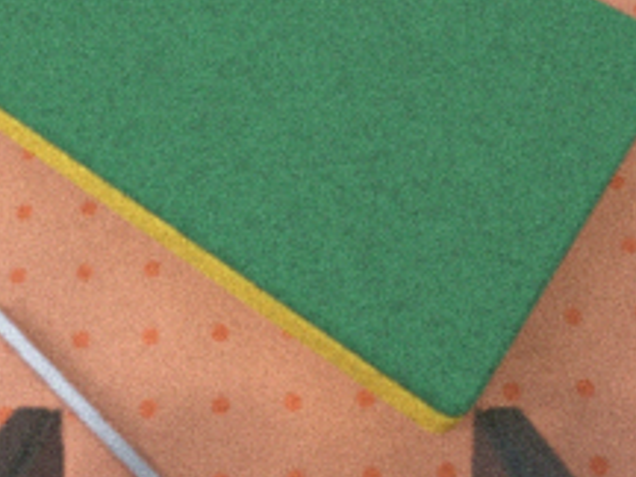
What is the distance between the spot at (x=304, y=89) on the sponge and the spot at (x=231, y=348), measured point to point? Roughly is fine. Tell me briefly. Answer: ~5 cm
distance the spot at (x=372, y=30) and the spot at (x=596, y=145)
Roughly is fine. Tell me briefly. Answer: It's about 4 cm.
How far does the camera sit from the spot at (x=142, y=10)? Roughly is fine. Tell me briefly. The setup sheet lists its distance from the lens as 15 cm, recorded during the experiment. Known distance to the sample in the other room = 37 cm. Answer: 15 cm.
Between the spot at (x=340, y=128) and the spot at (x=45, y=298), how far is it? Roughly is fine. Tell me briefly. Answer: I get 6 cm.
